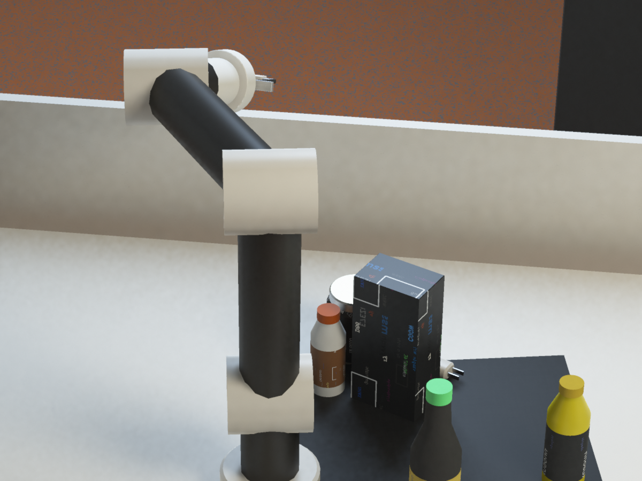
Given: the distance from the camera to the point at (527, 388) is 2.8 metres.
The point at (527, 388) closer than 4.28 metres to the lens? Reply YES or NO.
YES
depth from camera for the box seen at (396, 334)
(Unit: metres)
2.68 metres.
